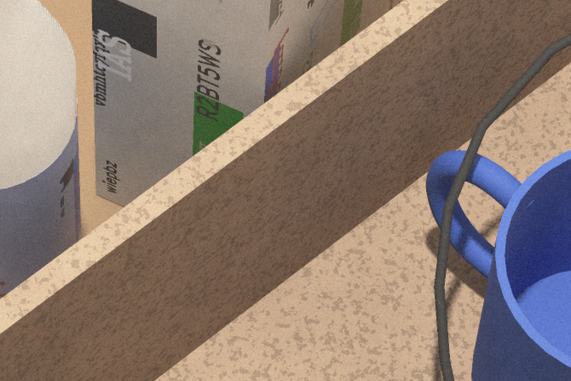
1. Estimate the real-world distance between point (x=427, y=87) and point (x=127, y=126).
10.1 cm
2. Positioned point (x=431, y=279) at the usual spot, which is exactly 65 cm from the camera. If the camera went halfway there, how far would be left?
32.5 cm
